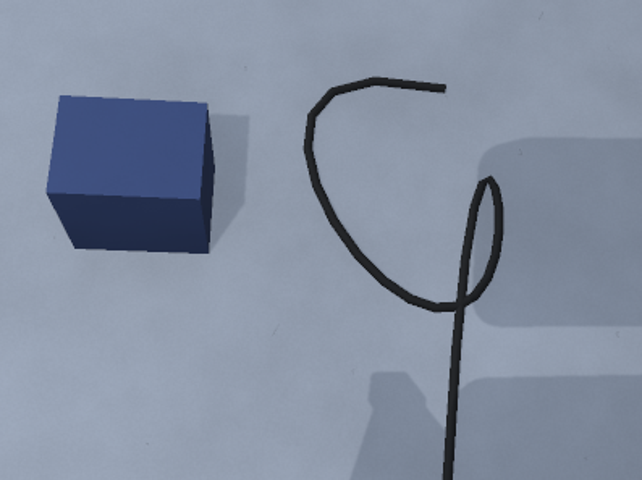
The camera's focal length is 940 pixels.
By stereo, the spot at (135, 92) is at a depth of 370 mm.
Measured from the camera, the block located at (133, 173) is 305 mm away.
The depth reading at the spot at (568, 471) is 322 mm.
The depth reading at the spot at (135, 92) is 370 mm.
